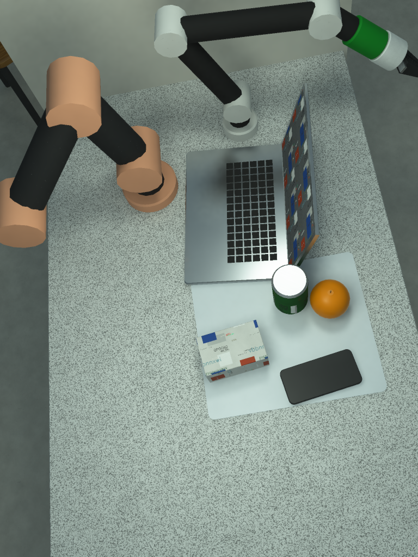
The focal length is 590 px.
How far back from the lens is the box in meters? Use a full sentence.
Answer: The range from the camera to the box is 1.201 meters.
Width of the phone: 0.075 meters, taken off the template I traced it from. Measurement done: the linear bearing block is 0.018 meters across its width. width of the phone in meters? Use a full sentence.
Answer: Measured across, the phone comes to 0.075 meters.
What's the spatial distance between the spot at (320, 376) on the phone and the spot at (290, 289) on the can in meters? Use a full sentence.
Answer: The direct distance between the spot at (320, 376) on the phone and the spot at (290, 289) on the can works out to 0.194 meters.
